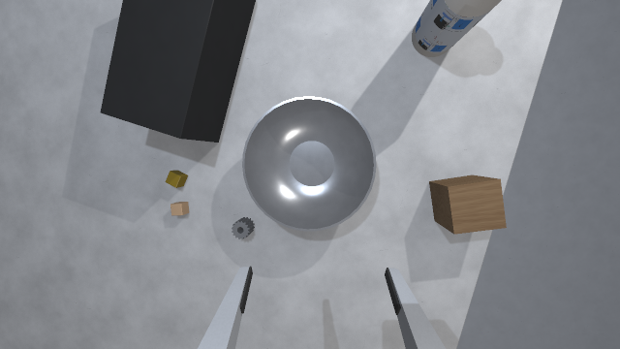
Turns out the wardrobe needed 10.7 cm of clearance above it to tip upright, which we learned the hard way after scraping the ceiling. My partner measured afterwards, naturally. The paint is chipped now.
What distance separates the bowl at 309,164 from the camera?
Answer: 35.2 cm
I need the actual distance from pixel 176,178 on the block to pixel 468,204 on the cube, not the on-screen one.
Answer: 39.6 cm
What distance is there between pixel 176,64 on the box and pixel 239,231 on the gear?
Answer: 23.2 cm
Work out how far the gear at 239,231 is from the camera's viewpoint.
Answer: 35.8 cm
